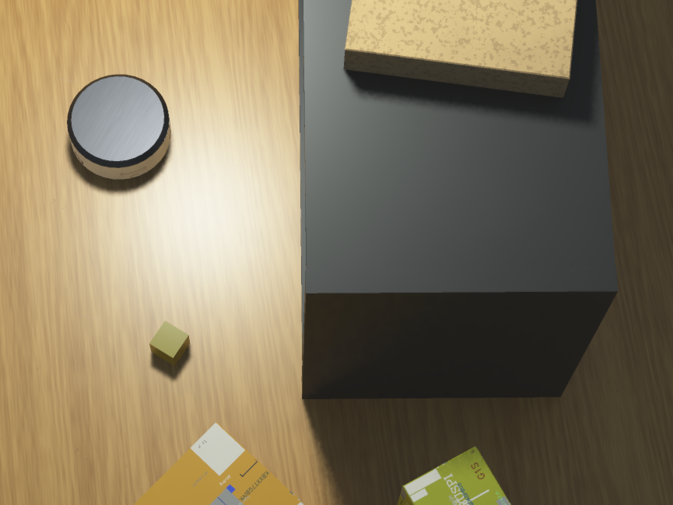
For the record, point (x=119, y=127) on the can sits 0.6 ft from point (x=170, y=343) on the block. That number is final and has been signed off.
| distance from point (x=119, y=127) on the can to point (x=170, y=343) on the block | 0.6 ft |
